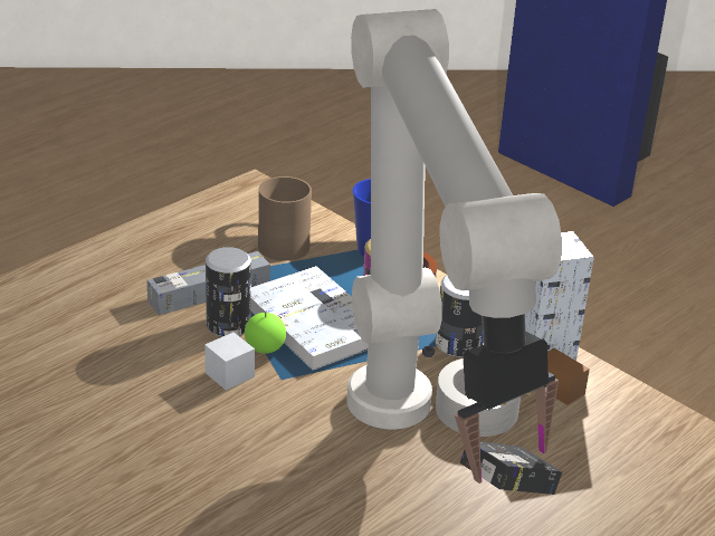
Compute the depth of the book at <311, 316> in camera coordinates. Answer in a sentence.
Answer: I'd say 2.03 m.
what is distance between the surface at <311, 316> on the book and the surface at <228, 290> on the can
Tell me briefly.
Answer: Just about 0.14 m.
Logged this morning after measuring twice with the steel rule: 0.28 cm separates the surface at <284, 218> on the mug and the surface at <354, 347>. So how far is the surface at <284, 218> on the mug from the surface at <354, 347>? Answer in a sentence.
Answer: That 0.28 cm doesn't fit this picture. I'd estimate 0.28 m.
